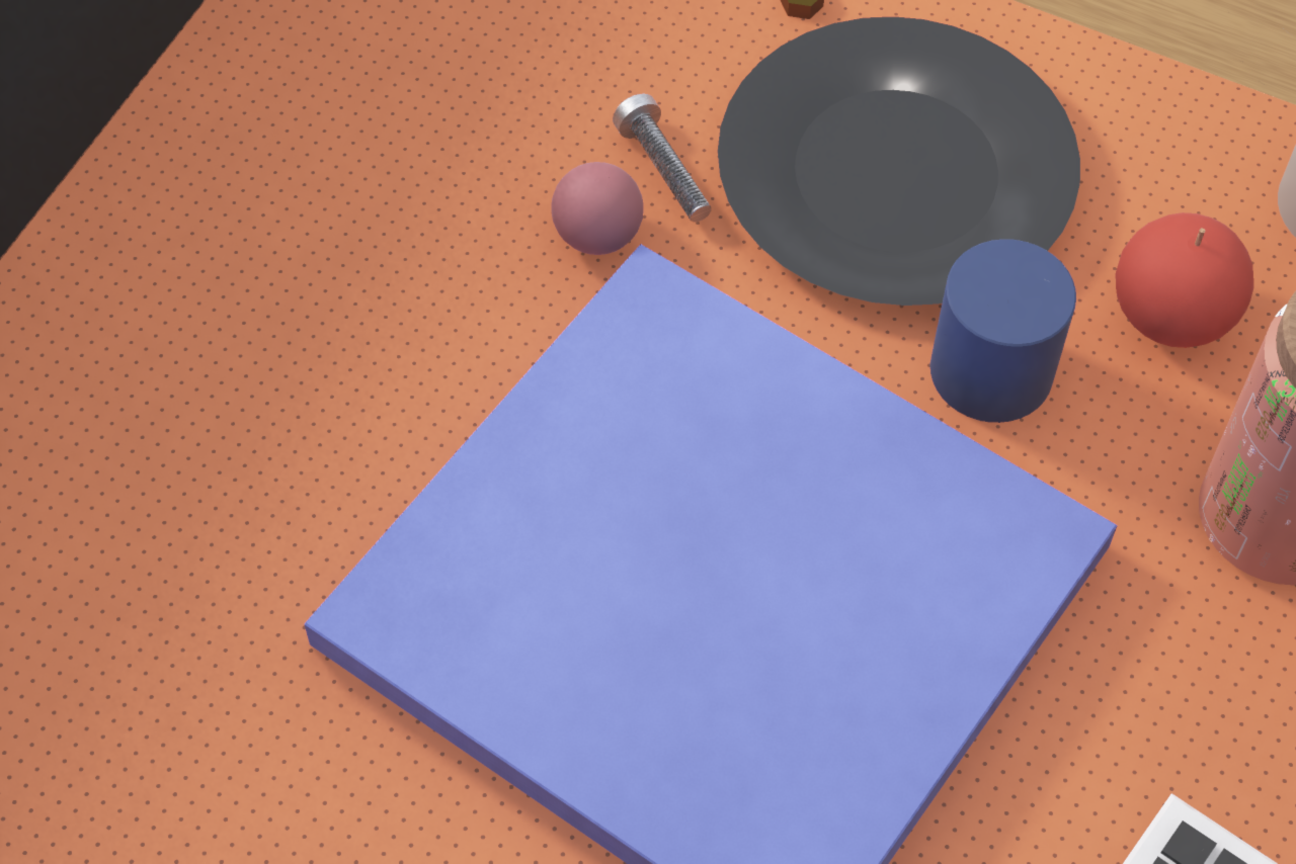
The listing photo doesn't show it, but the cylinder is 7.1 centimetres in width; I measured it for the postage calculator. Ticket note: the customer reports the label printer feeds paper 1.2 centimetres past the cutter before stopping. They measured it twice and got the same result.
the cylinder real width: 7.1 centimetres
